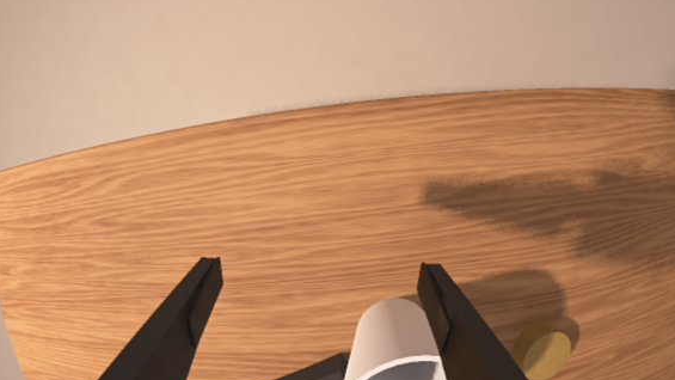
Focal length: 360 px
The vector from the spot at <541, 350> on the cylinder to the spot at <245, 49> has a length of 111.2 cm.
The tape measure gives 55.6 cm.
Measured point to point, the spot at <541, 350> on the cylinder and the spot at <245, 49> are 55.6 cm apart.
